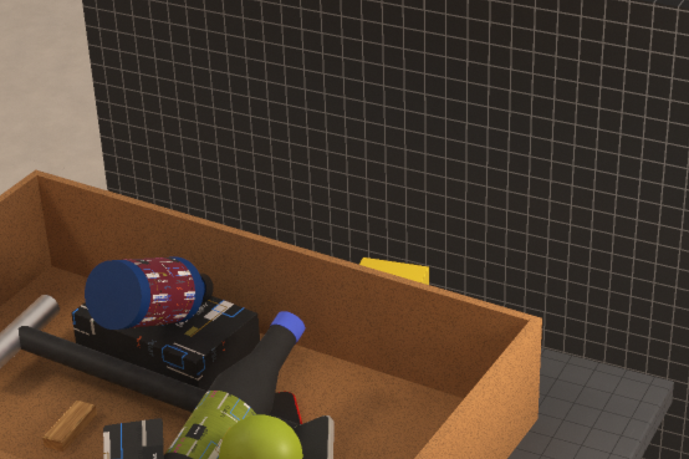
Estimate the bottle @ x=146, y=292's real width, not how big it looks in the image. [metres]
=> 0.06 m.
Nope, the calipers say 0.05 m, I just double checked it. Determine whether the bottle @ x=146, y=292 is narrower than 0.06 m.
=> Yes.
